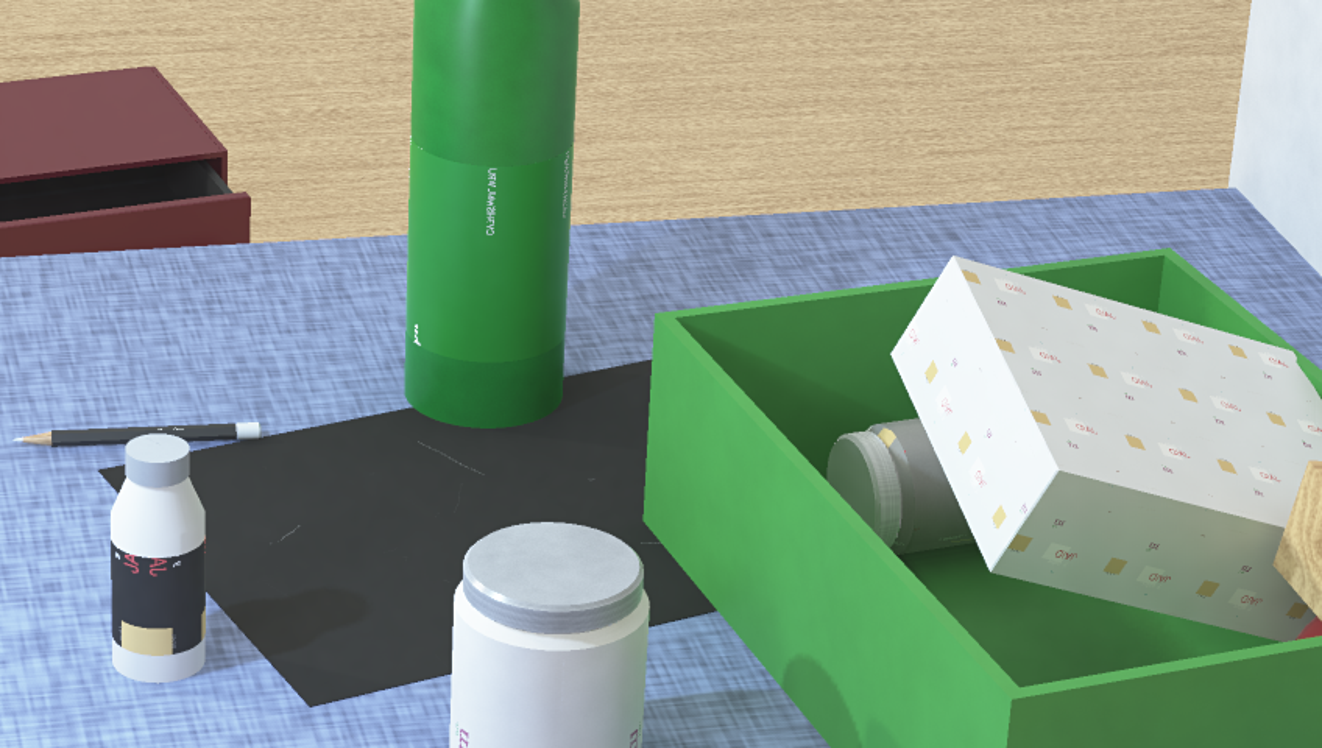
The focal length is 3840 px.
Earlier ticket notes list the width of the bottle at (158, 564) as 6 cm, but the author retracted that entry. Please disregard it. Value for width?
4 cm.
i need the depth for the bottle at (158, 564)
181 cm.
